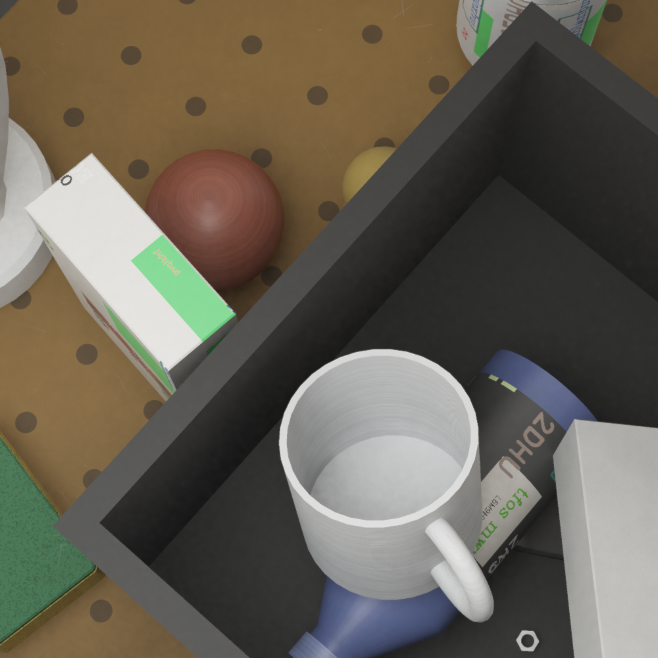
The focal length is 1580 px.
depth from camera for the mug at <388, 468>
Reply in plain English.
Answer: Close to 72.6 centimeters.
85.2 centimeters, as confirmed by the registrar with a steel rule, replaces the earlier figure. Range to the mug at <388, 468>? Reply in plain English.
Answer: Using the given value, 85.2 centimeters.
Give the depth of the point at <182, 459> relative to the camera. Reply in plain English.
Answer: 79.4 centimeters from the camera.
